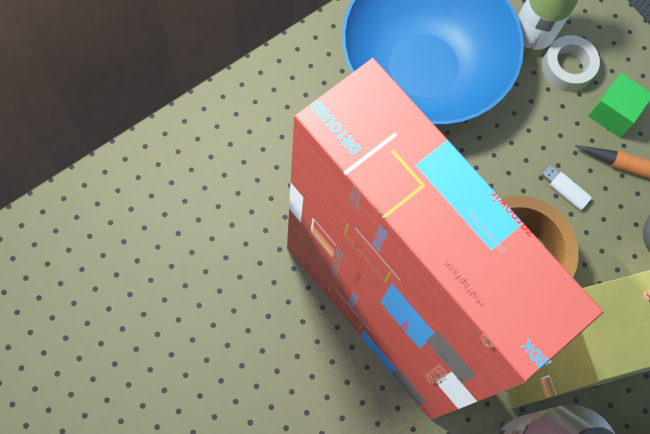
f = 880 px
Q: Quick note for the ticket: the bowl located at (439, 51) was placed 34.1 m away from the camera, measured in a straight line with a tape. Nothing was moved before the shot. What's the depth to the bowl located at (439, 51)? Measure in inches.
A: That 34.1 m doesn't fit this picture. I'd estimate 34.1 in.
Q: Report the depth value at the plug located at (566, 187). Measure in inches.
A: 32.6 in
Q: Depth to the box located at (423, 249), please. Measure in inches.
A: 19.4 in
